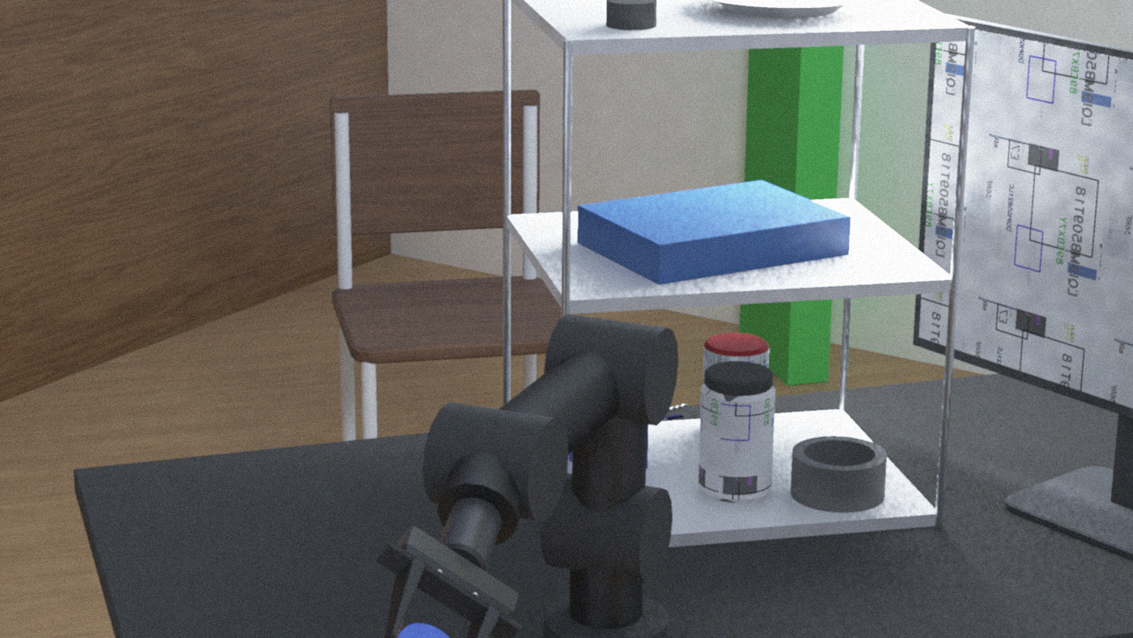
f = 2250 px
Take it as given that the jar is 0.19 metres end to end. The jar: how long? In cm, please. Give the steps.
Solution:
True size = 19.0 cm (as stated)
So the length is 19.0 cm.
